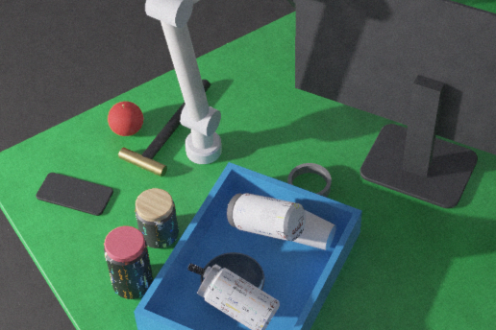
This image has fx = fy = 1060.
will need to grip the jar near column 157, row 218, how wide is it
Approx. 0.08 metres.
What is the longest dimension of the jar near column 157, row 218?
Approx. 0.13 metres.
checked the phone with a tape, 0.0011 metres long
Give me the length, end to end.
Roughly 0.16 metres. The 0.0011 metres figure must have the wrong number or unit.
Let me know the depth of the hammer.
Approx. 2.33 metres.
